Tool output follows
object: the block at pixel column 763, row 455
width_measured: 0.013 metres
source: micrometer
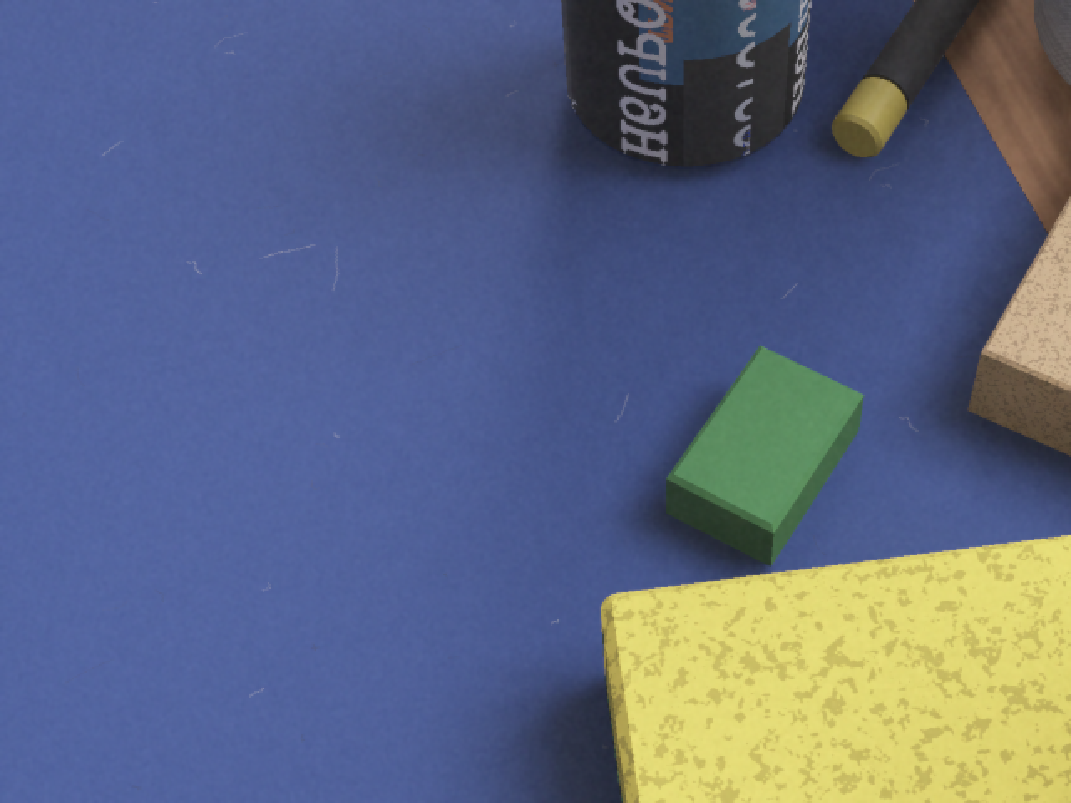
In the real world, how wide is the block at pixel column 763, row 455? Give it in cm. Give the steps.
True size = 1.3 cm (given)
There's nothing to calculate: the width is 1.3 cm.
